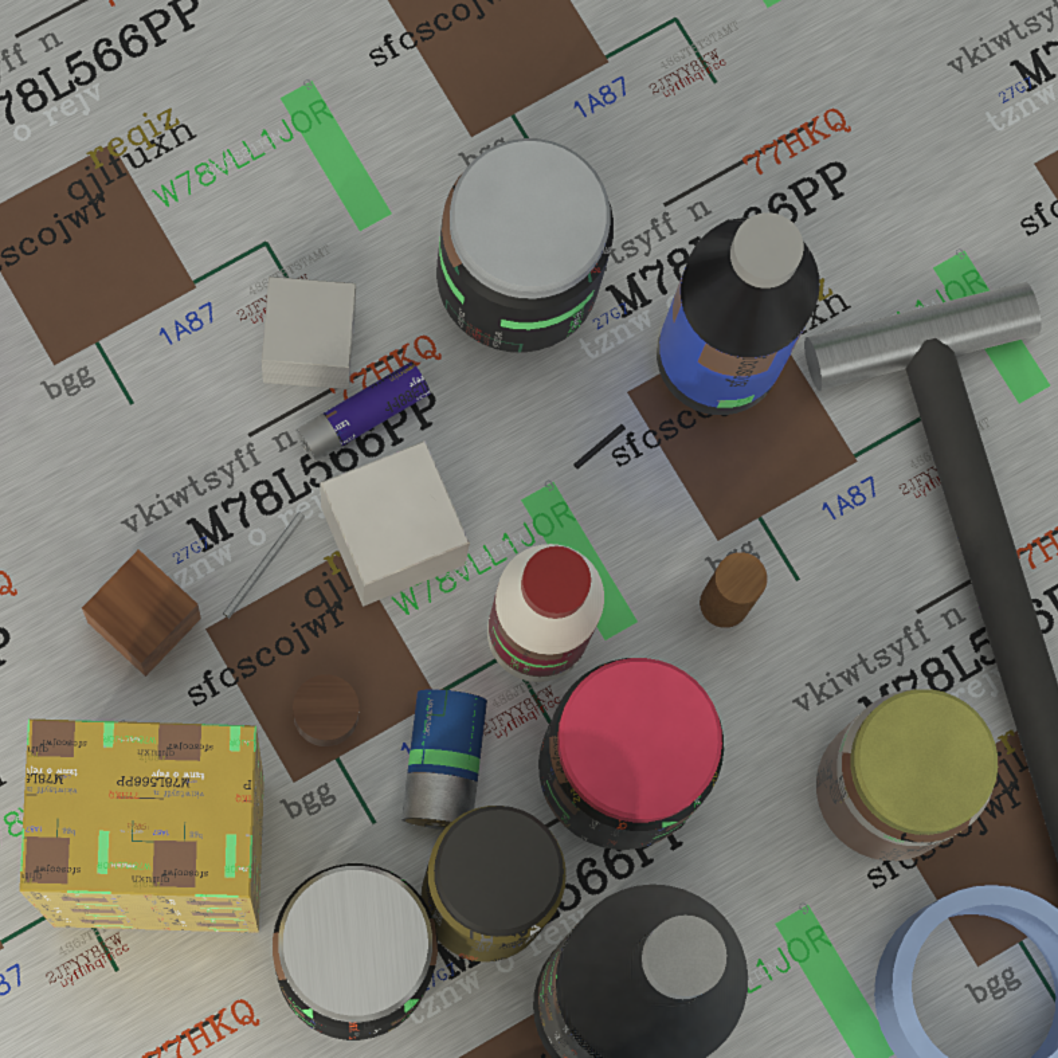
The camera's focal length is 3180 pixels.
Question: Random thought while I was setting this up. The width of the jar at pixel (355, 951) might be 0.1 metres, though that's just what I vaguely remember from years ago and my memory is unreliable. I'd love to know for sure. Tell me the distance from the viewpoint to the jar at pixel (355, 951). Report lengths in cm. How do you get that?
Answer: True span: about 7.0 cm
Opposite edges: (273, 951), (437, 951)
Span in the image = 437 - 273 = 164 px
Depth = focal length * true span / span in the image = 3180 * 7.0 / 164 = 135.7 cm
